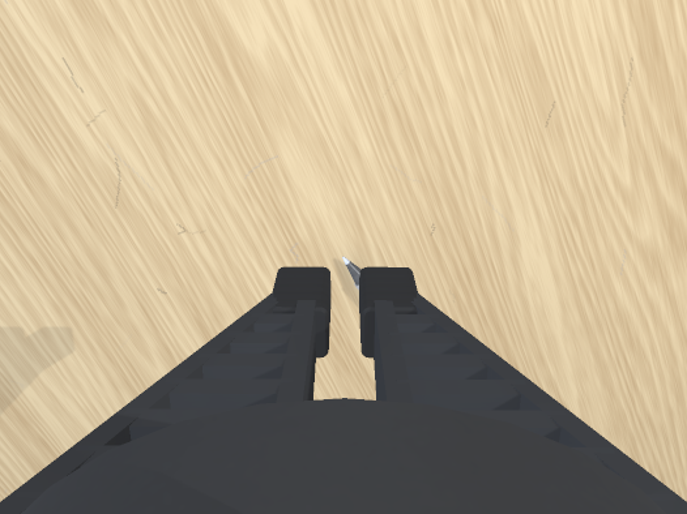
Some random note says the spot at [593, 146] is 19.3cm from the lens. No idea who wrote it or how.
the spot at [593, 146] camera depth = 21.5cm
